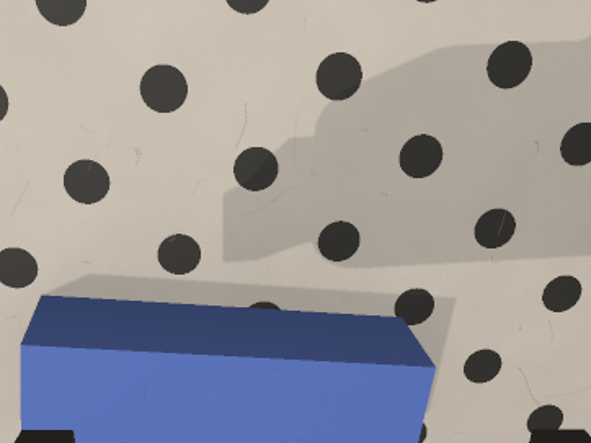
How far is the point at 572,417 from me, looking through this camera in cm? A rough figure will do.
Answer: 25 centimeters.
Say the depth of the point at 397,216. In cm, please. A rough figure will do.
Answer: 21 centimeters.
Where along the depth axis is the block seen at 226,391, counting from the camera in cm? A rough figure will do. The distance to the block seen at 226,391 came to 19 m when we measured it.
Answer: It looks closer to 19 centimeters, so I'd double-check that 19 m.
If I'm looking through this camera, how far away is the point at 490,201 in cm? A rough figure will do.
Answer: 22 centimeters.
